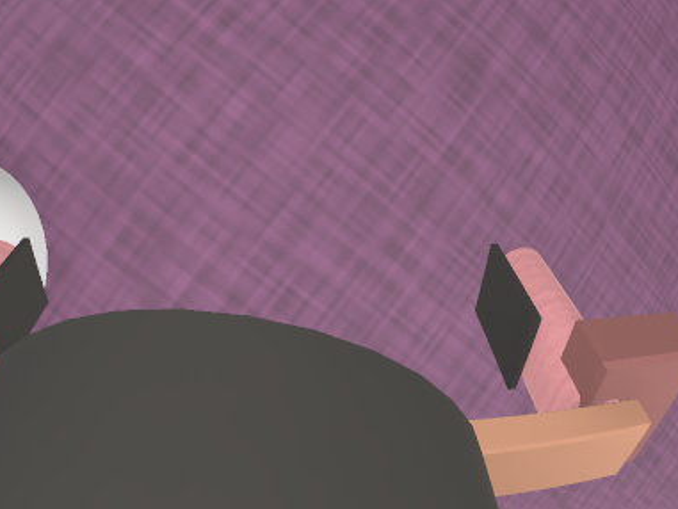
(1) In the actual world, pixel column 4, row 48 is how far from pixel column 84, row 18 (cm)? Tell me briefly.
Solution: Around 3.9 centimeters, point to point.
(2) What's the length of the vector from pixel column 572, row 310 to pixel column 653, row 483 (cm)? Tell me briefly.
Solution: 29.7 centimeters
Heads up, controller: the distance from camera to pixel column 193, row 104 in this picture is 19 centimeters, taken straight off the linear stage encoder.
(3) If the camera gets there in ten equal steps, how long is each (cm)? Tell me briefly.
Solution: That would be 1.9 centimeters.
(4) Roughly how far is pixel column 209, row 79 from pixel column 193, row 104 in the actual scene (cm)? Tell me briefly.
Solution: Straight line: 1.2 centimeters.
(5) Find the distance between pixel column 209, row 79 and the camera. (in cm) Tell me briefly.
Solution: It's 19 centimeters away.
